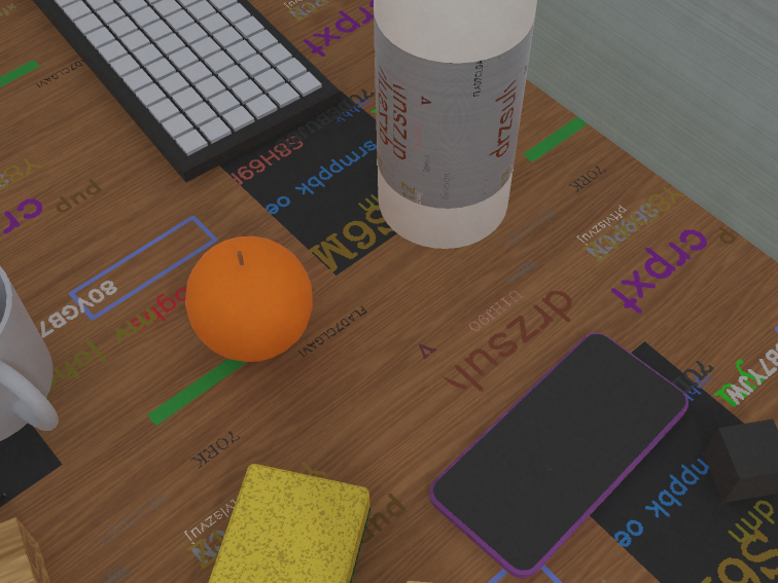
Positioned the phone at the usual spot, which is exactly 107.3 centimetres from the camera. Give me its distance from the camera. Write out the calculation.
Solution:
Distance from the camera: about 107.3 cm (given)
So the depth is 107.3 cm.
